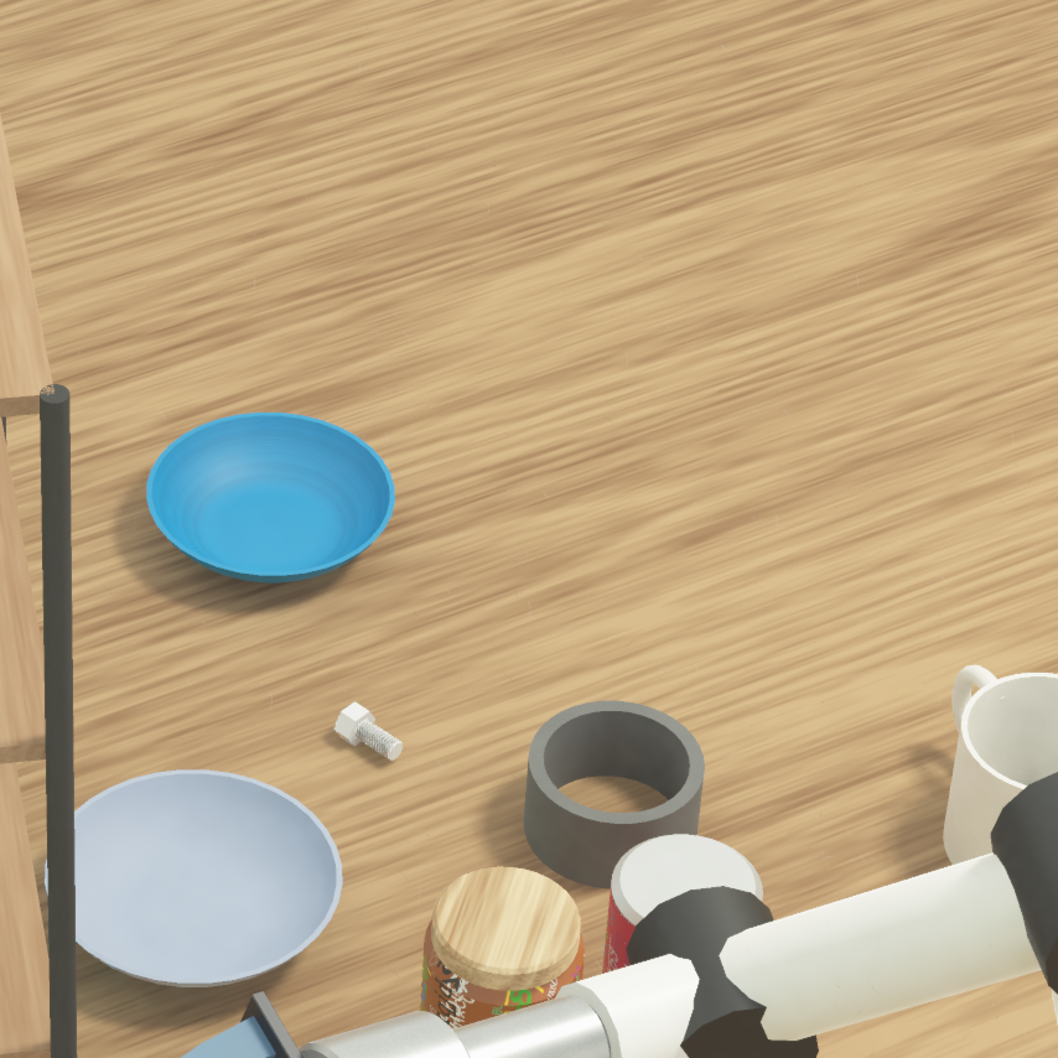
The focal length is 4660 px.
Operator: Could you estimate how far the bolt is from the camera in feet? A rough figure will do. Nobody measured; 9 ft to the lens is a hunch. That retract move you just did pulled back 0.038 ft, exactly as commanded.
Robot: 8
